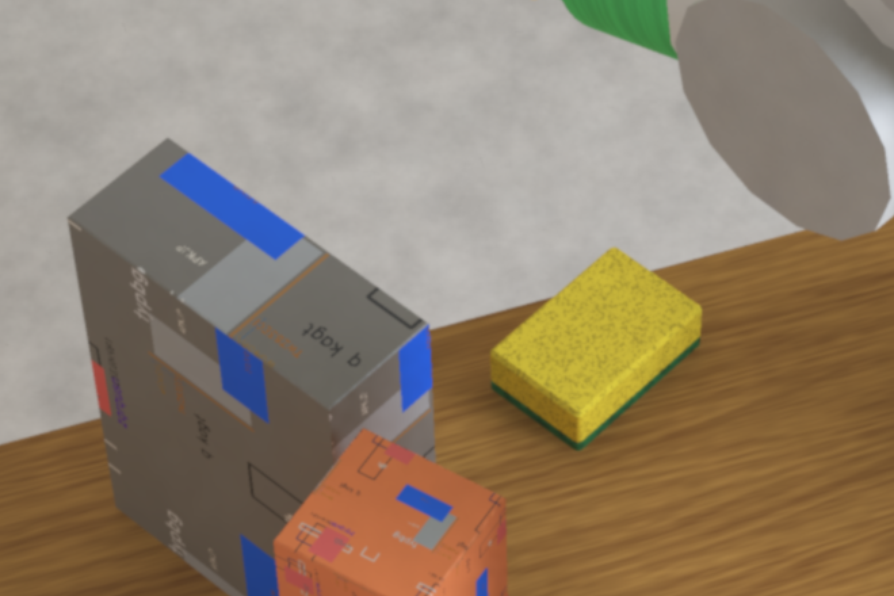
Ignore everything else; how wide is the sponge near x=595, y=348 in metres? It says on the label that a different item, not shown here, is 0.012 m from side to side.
0.06 m
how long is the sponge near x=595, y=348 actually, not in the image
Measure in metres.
0.09 m
